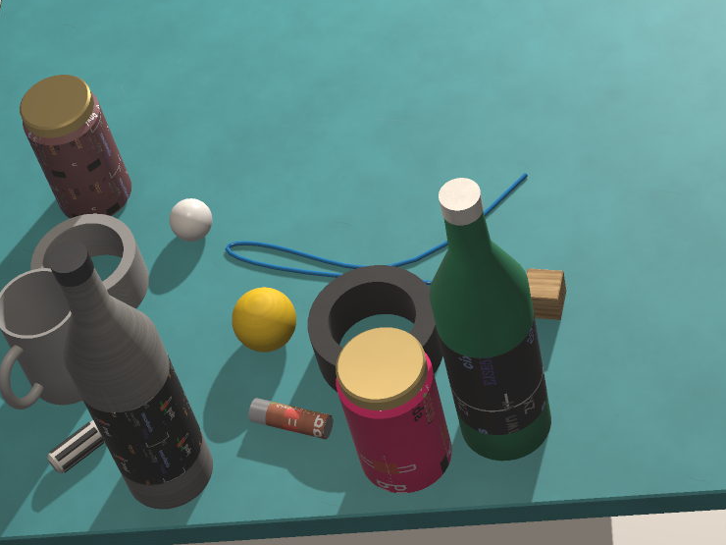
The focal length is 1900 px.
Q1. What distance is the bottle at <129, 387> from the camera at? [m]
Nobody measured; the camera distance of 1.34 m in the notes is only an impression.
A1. About 1.46 m

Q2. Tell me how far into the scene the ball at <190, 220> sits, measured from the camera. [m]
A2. About 1.74 m

